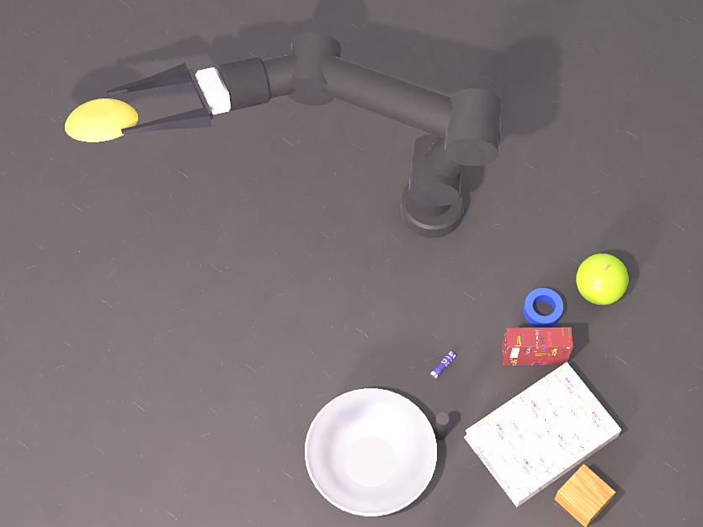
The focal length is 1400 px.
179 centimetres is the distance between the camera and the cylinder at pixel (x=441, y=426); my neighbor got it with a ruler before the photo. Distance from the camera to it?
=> It's 179 centimetres away.
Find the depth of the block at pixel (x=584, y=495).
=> 177 centimetres.
